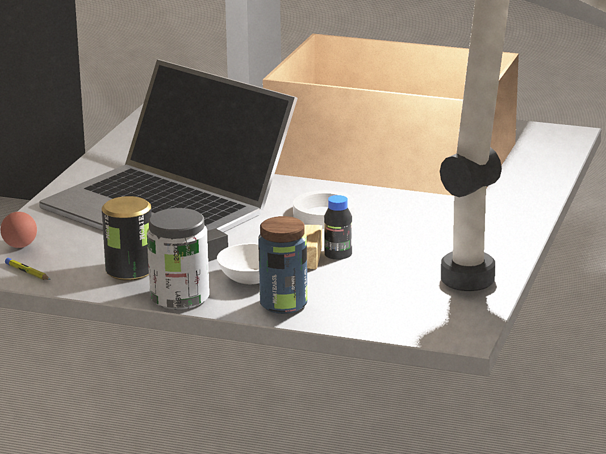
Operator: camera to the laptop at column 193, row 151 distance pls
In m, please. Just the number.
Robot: 3.05
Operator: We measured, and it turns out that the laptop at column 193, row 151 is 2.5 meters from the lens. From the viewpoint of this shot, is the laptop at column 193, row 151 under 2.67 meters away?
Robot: yes
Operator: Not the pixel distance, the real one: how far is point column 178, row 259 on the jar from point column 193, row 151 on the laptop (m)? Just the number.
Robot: 0.39
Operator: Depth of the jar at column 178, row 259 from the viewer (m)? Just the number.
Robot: 2.14
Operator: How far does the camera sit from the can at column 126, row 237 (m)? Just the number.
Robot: 2.22
